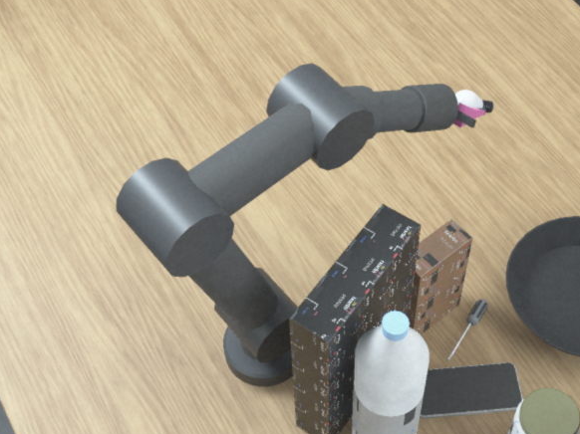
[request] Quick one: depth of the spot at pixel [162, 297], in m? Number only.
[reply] 1.563
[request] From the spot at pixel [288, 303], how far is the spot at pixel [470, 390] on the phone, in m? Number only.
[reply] 0.291
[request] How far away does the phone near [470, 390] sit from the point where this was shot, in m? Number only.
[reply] 1.451
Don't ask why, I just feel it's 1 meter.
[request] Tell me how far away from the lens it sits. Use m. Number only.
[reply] 1.451
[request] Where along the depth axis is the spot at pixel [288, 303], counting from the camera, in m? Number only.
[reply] 1.389
